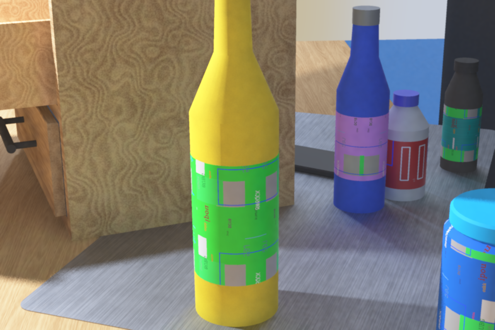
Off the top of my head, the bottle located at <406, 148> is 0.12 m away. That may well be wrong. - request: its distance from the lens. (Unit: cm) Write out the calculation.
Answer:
True size ≈ 13.1 cm
Endpoints: (404, 201), (410, 90)
Apparent size = √((410 - 404)² + (201 - 90)²) = 111 px
Focal length ≈ 860 px
Distance = focal length · true size / apparent size = 860 · 13.1 / 111 = 101.5 cm
